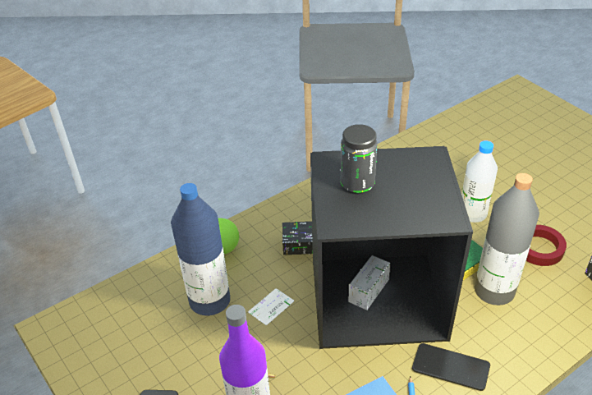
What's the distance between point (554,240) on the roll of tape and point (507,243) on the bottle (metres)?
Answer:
roughly 0.3 m
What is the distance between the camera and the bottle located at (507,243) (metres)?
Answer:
roughly 1.32 m
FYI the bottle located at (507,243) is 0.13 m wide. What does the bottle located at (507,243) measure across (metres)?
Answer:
0.13 m
